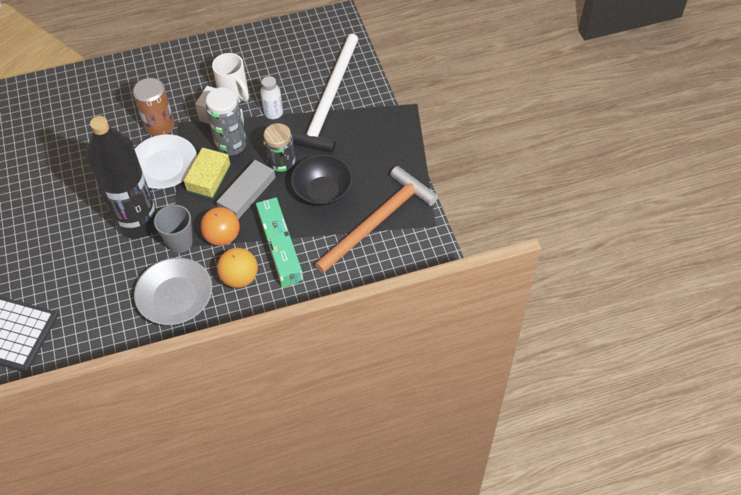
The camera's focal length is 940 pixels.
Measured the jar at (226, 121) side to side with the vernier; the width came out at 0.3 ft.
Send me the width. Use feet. 0.3 ft
